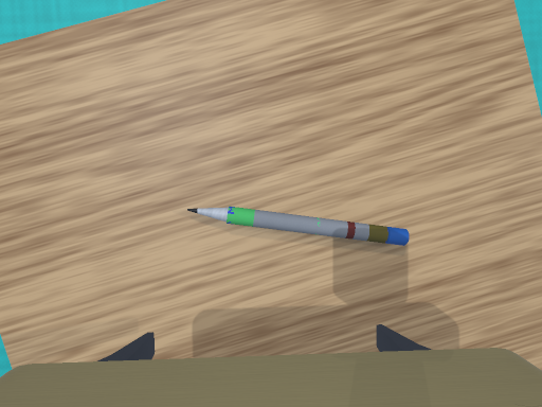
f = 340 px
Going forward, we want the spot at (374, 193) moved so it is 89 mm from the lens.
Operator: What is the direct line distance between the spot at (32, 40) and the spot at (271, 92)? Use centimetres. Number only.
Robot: 14.1
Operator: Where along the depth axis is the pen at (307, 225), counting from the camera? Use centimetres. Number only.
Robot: 20.1
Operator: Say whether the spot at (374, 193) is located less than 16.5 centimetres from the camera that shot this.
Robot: no
